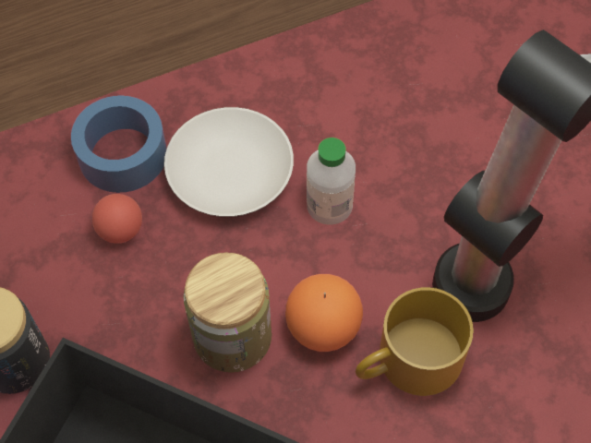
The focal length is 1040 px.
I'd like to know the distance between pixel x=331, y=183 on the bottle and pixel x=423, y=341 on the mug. Roughly 7.9 inches
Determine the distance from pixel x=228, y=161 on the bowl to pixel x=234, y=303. Roughly 10.8 inches
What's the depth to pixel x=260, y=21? Roughly 88.3 inches
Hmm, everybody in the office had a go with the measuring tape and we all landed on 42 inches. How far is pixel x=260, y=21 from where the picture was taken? 42 inches
